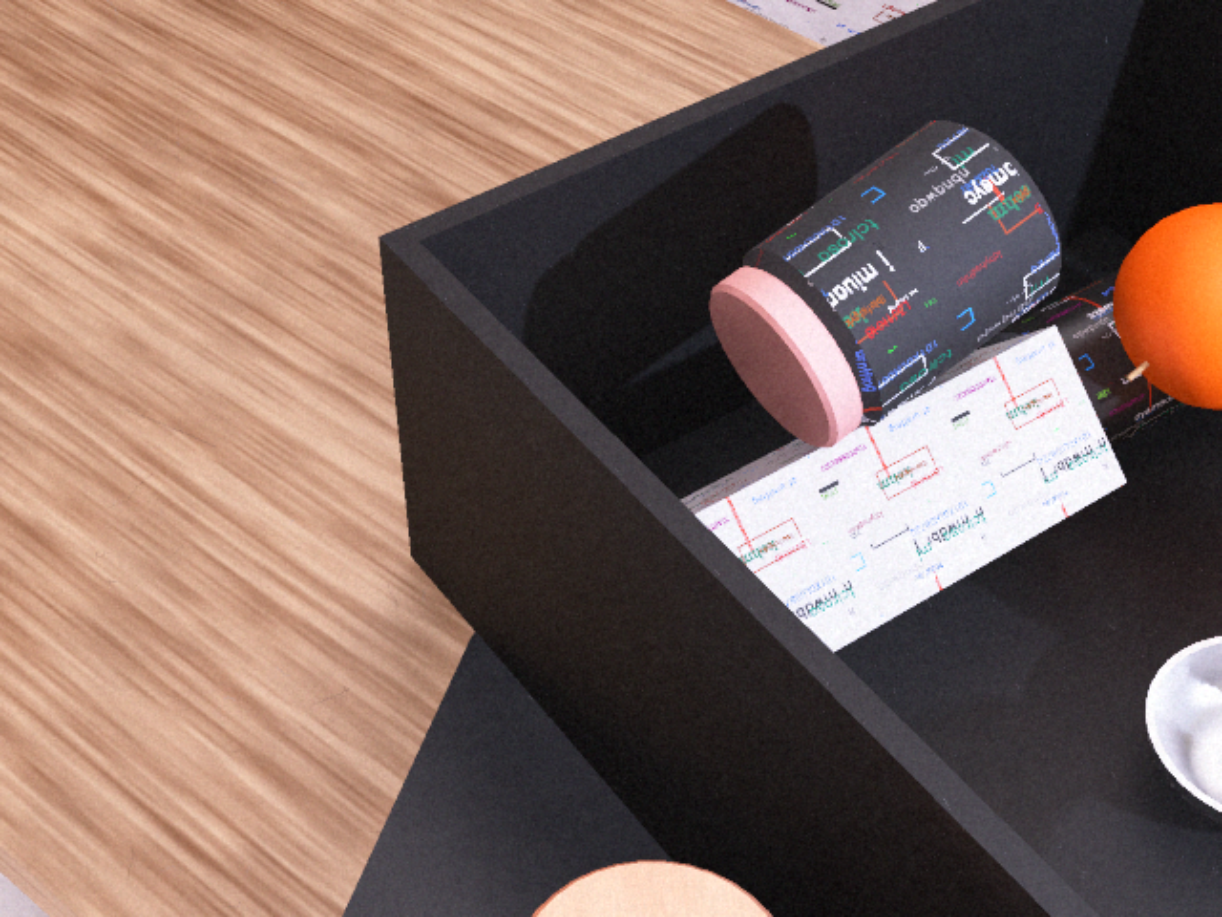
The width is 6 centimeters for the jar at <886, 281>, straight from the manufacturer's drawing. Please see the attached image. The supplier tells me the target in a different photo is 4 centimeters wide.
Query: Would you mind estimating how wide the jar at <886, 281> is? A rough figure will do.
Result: That's given as 6 centimeters.
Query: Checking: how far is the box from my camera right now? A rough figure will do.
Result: Depth: 60 centimeters.
